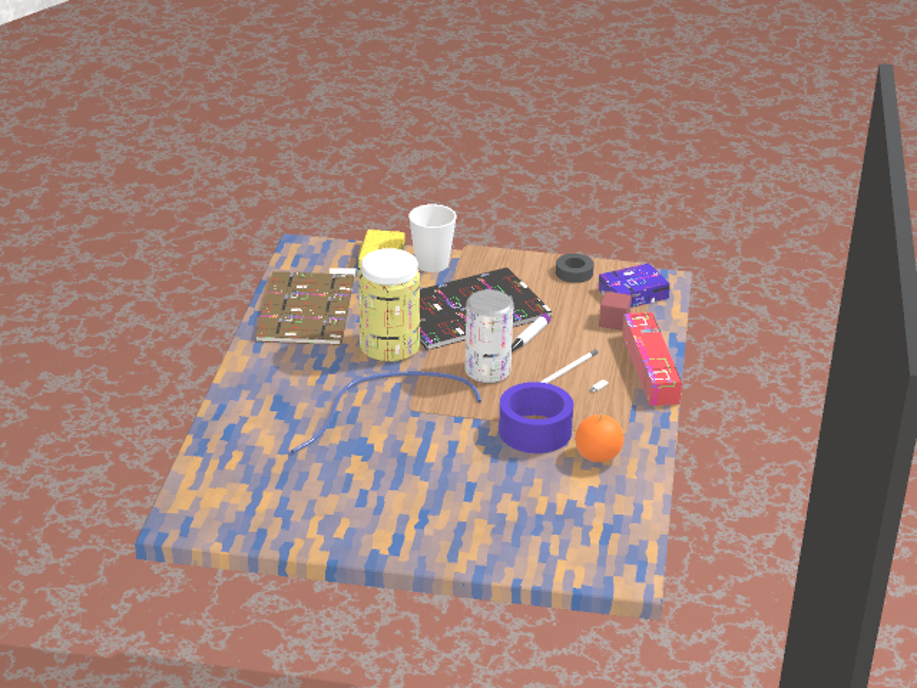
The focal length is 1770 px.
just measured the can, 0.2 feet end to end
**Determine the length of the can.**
0.2 feet

